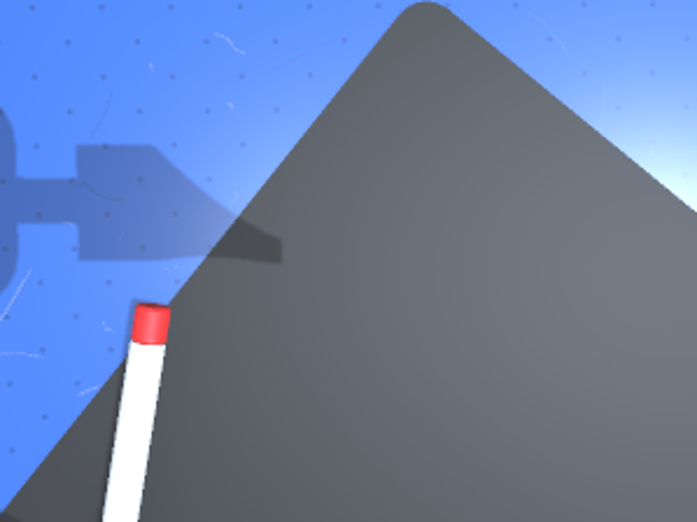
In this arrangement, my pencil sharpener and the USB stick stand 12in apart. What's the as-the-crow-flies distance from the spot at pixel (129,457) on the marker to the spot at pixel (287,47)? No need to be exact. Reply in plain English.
Around 6in, point to point.
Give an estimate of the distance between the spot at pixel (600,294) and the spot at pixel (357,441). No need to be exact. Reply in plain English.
About 4in, straight-line.
